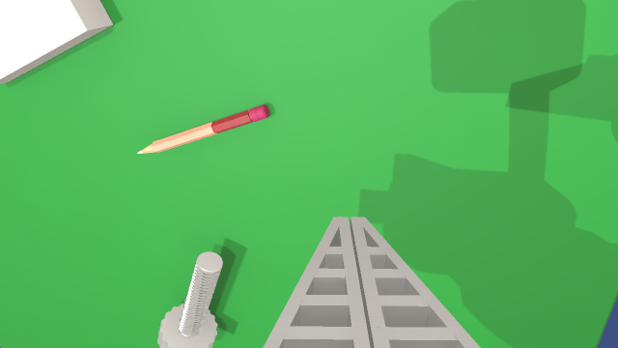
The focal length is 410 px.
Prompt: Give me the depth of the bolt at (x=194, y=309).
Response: 32.1 cm

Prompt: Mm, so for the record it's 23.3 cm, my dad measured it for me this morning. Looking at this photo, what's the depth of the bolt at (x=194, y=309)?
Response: 23.3 cm

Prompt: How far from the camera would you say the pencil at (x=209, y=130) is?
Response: 19.4 cm

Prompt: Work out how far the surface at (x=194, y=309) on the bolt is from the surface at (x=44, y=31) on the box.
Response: 15.9 cm

